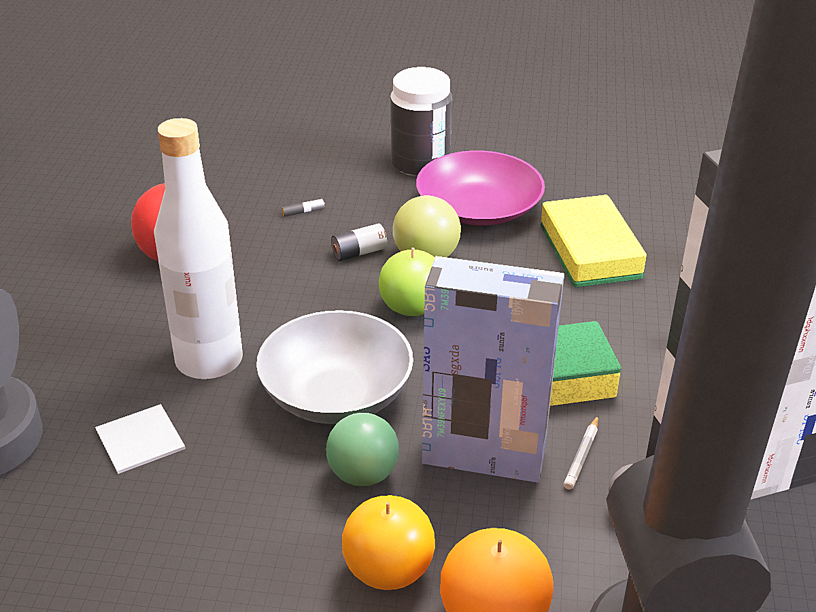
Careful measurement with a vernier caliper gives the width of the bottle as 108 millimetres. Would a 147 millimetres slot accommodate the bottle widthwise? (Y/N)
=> Y
